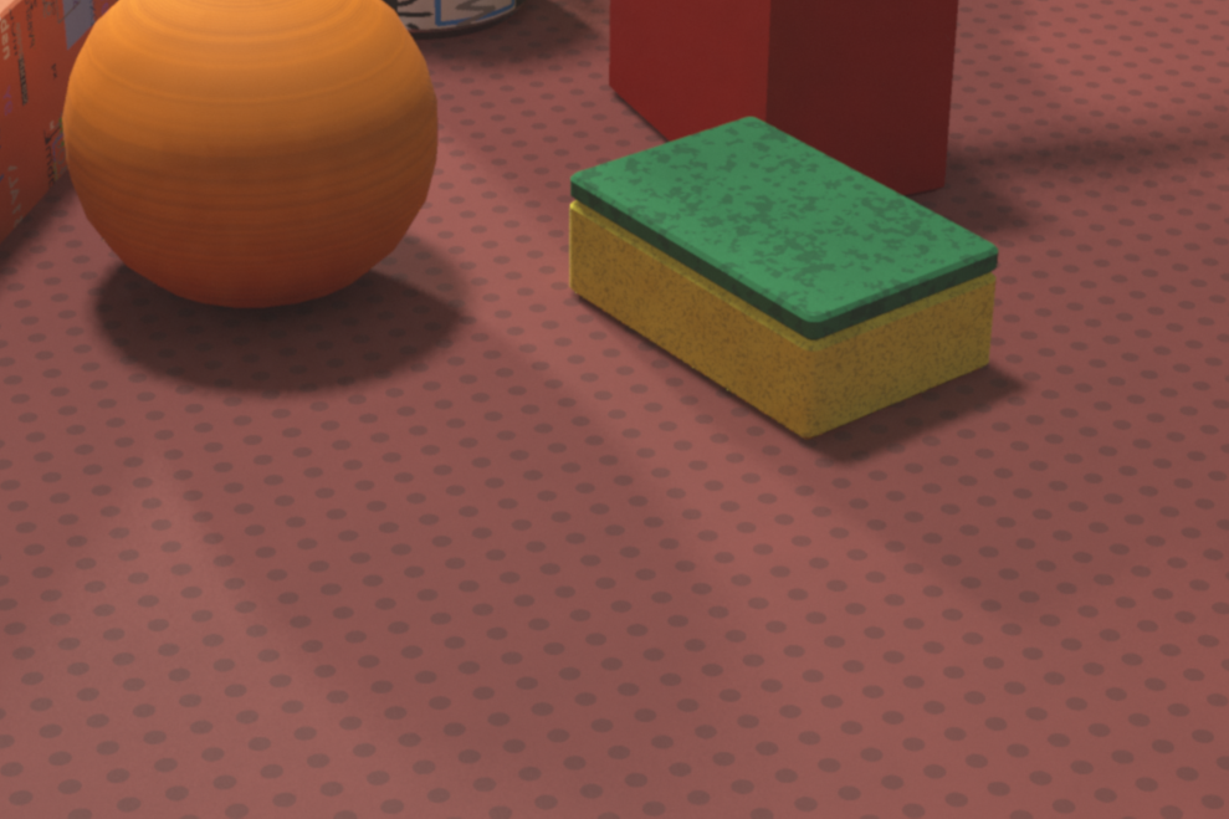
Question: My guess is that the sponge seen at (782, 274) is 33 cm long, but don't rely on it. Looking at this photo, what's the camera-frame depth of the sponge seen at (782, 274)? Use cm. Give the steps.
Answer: True span ≈ 10.0 cm
Edges: (579, 171), (962, 375)
Span in the image = √((962 − 579)² + (375 − 171)²) = 434 px
Focal length ≈ 2770 px
Distance from the camera = focal length × true span ÷ span in the image = 2770 × 10.0 ÷ 434 = 63.8 cm
